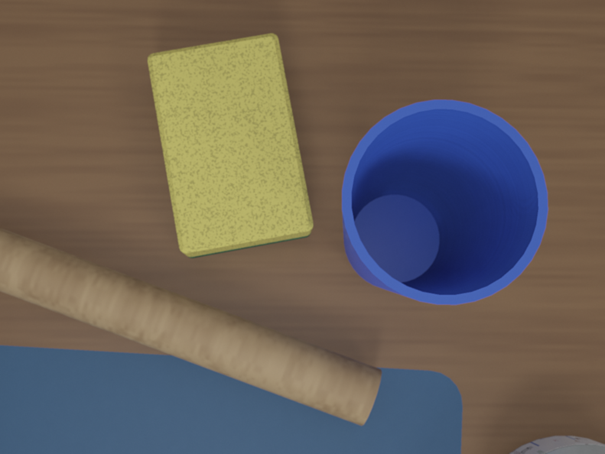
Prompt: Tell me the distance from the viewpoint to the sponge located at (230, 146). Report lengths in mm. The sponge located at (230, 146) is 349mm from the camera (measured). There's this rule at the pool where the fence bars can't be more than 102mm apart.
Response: 349

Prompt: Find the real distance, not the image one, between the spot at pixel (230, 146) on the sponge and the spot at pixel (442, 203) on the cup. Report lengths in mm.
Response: 95

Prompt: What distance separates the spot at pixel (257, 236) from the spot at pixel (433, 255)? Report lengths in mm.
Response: 83

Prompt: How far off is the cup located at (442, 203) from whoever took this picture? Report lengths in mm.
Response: 352

